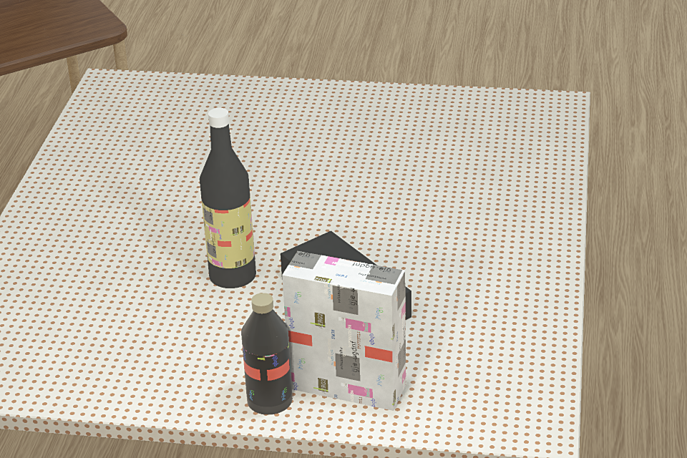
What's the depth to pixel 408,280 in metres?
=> 2.4 metres
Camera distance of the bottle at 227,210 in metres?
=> 2.31 metres
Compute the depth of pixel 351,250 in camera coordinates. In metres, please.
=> 2.38 metres
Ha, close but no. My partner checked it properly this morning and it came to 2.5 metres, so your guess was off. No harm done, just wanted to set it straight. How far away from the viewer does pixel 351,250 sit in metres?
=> 2.5 metres
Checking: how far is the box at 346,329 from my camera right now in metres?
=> 2.19 metres
